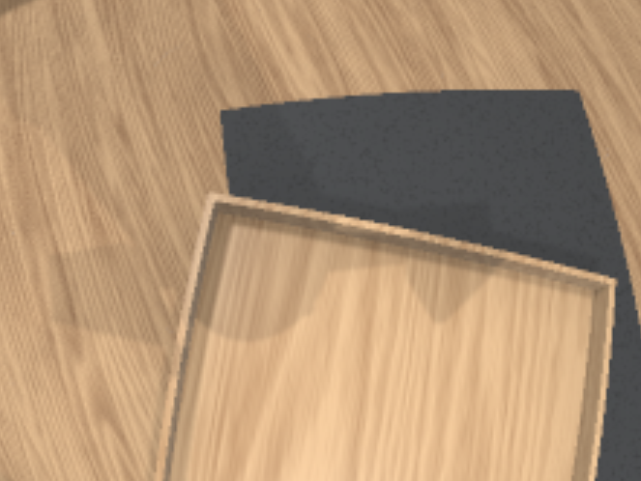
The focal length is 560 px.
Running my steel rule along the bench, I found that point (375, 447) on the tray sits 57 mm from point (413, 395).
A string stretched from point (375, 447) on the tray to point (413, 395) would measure 57 mm.
